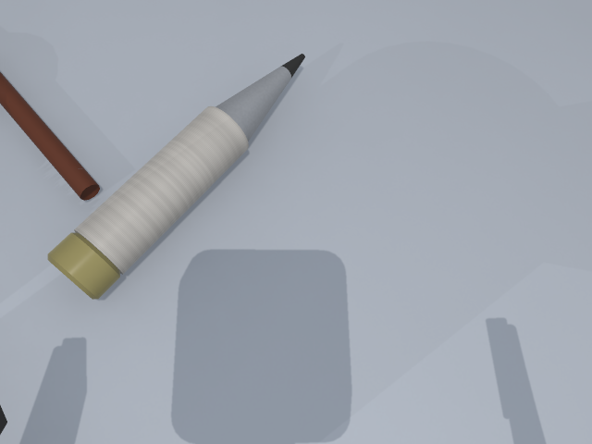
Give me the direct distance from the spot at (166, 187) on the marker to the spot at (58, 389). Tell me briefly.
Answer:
About 57 mm apart.
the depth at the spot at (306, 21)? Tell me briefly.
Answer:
The spot at (306, 21) sits about 181 mm away.
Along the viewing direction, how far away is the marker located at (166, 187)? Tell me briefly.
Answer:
135 mm from the camera.
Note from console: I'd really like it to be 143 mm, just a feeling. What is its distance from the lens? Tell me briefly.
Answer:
Maybe 135 mm.
